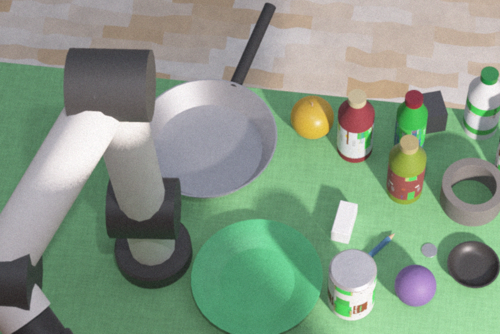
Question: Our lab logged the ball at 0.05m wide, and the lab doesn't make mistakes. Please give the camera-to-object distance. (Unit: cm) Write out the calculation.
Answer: Real size = 5.0 cm (as stated)
Edges: (394, 285), (436, 285)
Size in the image = 436 - 394 = 42 px
Focal length ~ 1270 px
Distance = focal length * real size / size in the image = 1270 * 5.0 / 42 = 151.2 cm
